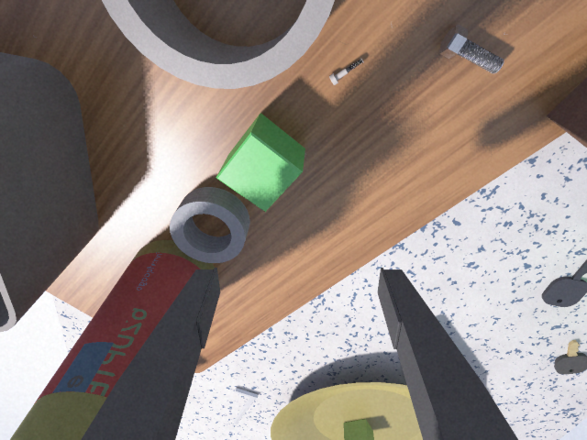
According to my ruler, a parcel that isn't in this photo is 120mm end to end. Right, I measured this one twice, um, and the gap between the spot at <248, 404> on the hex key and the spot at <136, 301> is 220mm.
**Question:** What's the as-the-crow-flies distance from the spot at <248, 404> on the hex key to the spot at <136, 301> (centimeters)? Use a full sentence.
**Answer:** Going straight from the spot at <248, 404> on the hex key to the spot at <136, 301> covers 22 centimeters.

